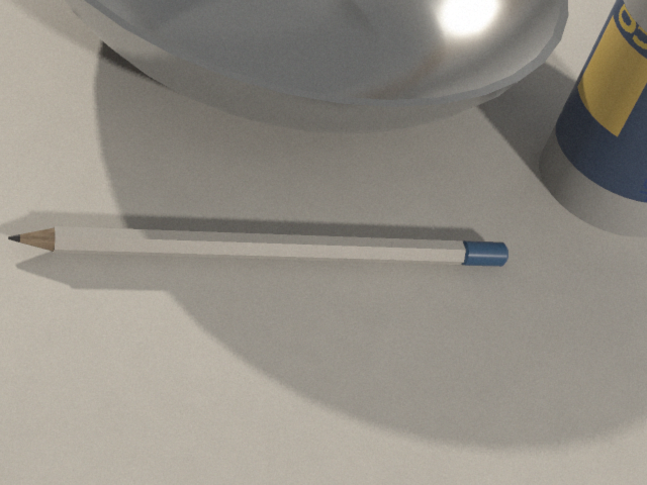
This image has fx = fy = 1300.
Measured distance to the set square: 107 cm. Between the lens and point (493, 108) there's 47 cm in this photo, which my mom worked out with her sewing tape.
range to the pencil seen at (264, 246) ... 38 cm
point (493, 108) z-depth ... 47 cm
